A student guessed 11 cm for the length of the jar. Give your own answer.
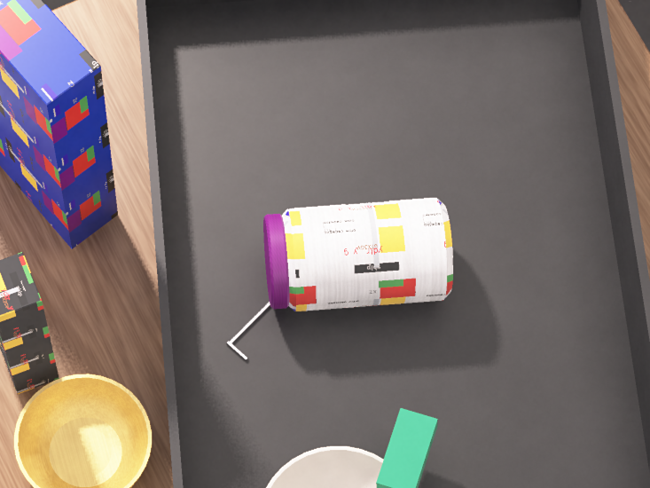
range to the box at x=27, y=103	164 cm
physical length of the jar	15 cm
